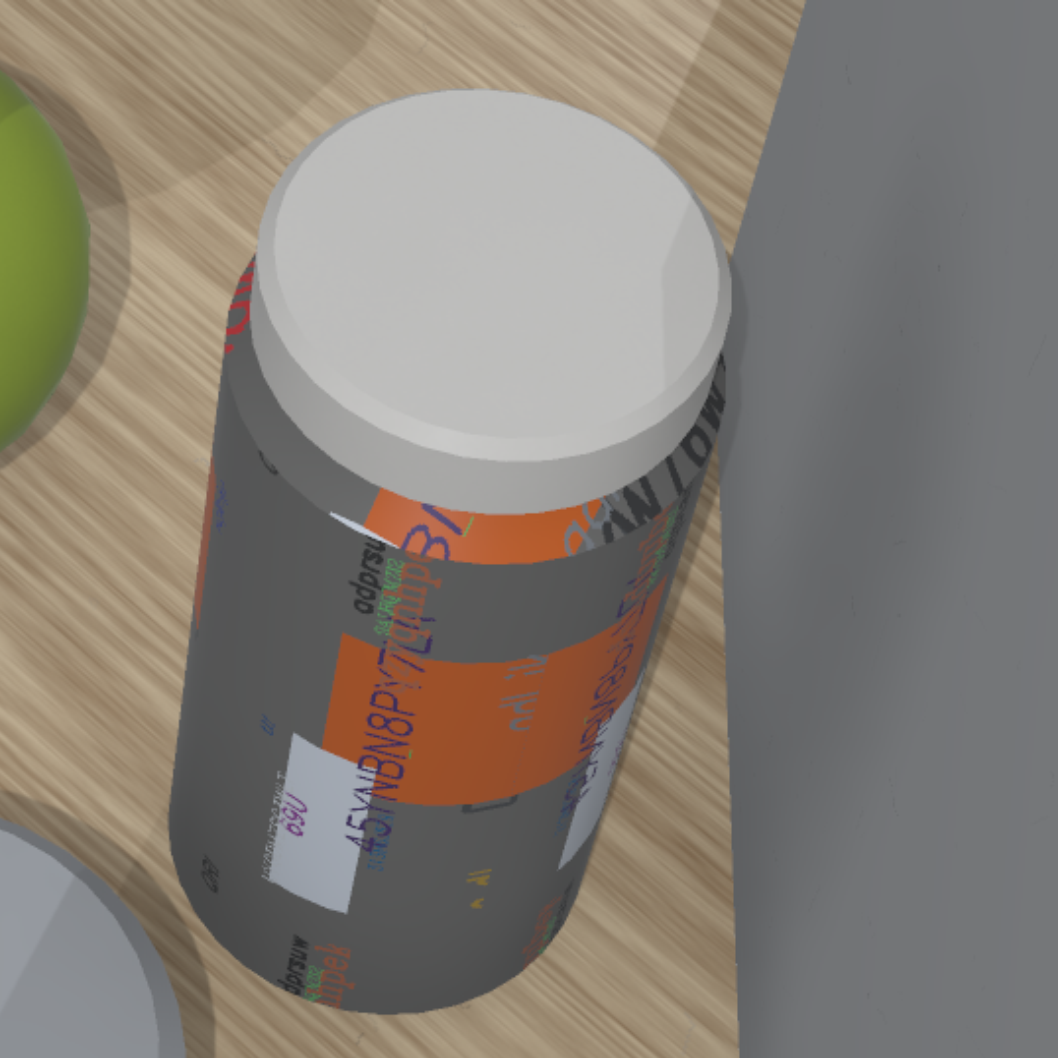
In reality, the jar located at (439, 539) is 2.5 inches wide.
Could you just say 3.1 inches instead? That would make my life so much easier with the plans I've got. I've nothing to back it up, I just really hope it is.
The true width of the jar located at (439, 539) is 2.5 inches.
